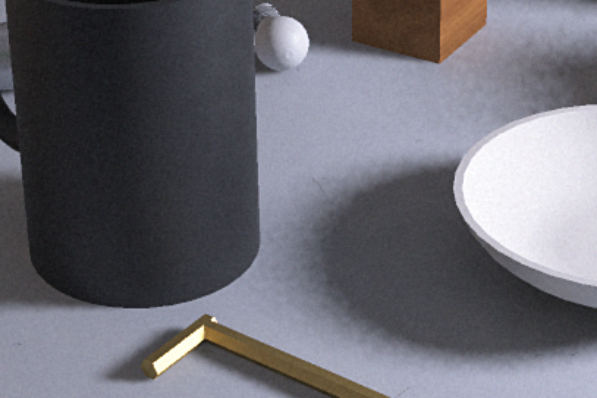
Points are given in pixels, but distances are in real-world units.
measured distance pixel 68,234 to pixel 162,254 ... 3.1 centimeters
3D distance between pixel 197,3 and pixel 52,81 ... 5.3 centimeters
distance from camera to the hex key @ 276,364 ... 63.1 centimeters
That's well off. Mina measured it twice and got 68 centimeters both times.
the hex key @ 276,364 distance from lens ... 68 centimeters
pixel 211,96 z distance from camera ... 68.5 centimeters
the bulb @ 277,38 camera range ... 85.1 centimeters
